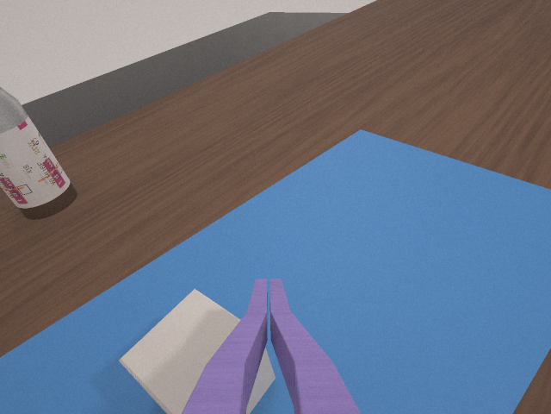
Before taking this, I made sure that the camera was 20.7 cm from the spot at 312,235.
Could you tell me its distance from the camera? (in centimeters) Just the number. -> 20.7
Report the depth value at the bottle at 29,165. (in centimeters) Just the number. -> 24.5
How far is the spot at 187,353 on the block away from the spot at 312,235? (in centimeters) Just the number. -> 10.8
